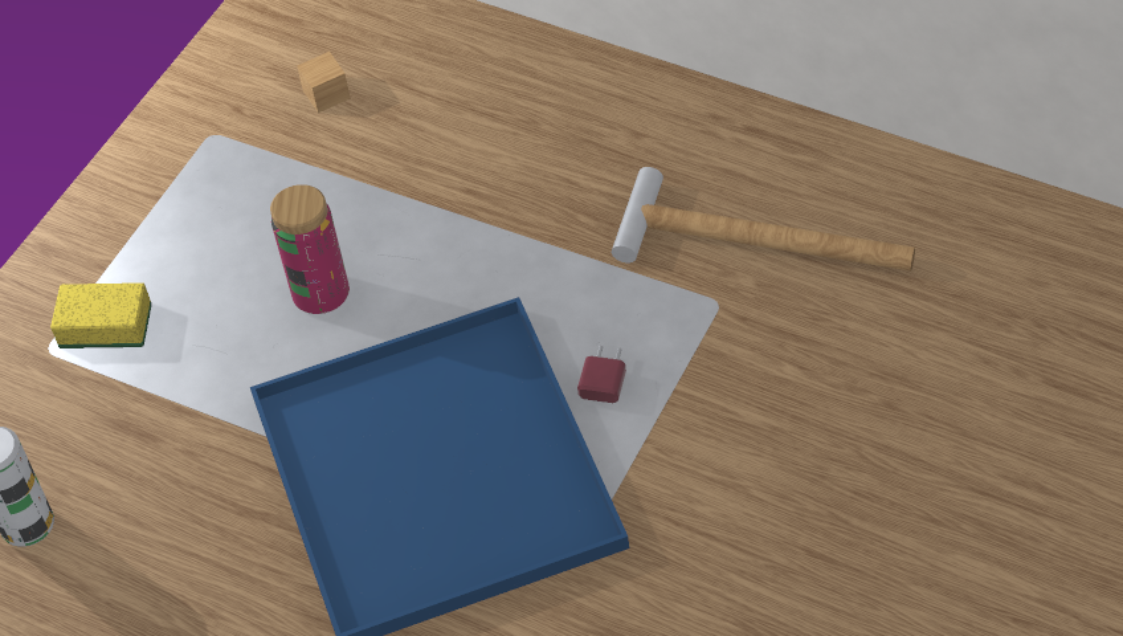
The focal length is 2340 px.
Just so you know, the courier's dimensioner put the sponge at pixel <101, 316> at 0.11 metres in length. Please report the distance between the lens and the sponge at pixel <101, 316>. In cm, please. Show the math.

Actual span ≈ 11.0 cm (as stated)
Edges: (53, 316), (148, 314)
Span in pixels = √((148 - 53)² + (316 - 314)²) = 95 px
Depth = focal length × actual span / span in pixels = 2340 × 11.0 / 95 = 270.9 cm
